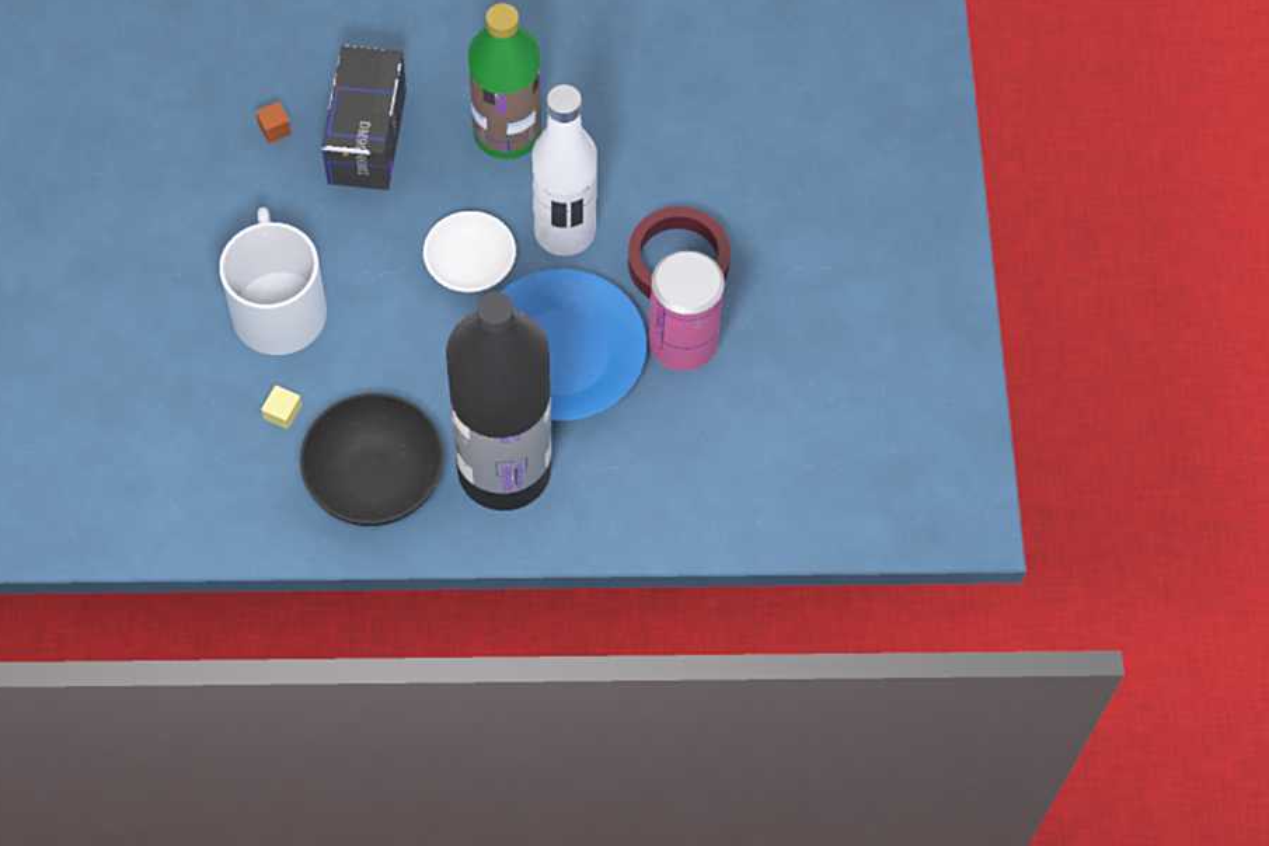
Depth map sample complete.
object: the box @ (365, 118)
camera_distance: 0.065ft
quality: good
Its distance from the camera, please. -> 0.065ft can't be right. It looks like about 7.9ft.
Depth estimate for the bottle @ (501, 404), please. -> 6.9ft
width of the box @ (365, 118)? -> 0.2ft
